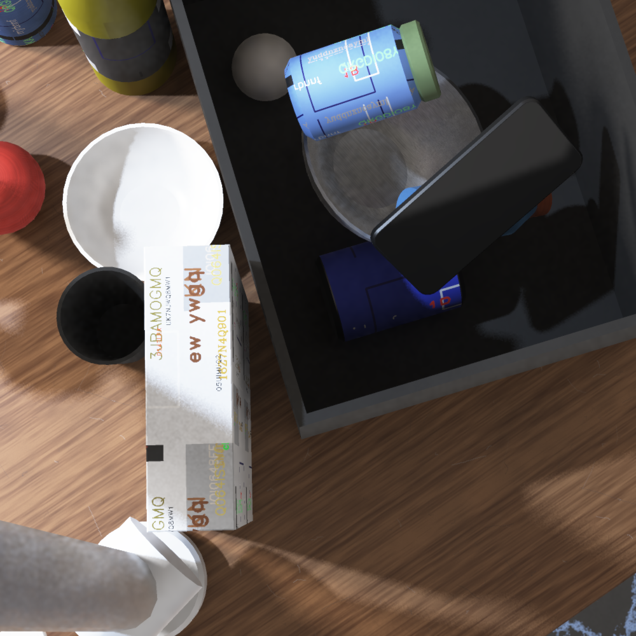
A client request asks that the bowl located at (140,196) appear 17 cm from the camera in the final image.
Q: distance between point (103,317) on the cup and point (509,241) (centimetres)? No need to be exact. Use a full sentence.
The distance from point (103,317) on the cup to point (509,241) is 35 cm.
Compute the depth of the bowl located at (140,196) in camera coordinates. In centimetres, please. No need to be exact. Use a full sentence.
The depth of the bowl located at (140,196) is 117 cm.
